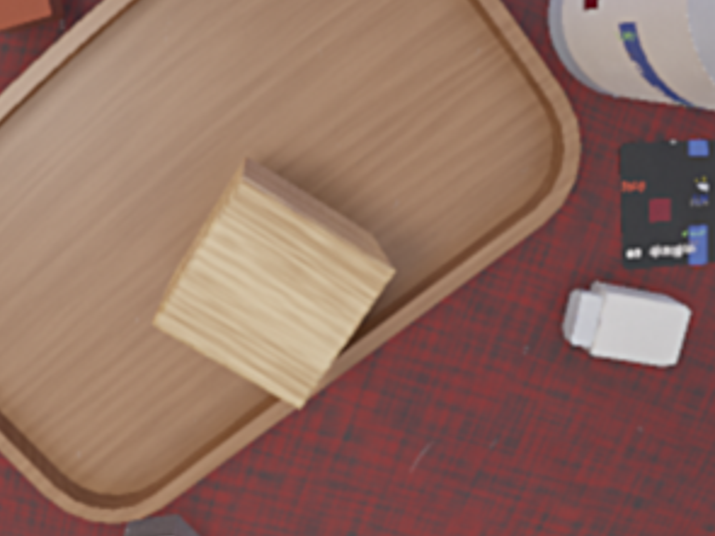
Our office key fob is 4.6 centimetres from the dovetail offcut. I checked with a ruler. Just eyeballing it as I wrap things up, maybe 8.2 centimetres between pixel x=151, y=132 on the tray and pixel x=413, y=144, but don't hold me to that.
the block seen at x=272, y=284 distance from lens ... 25.4 centimetres
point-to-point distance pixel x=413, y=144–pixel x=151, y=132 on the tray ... 9.9 centimetres
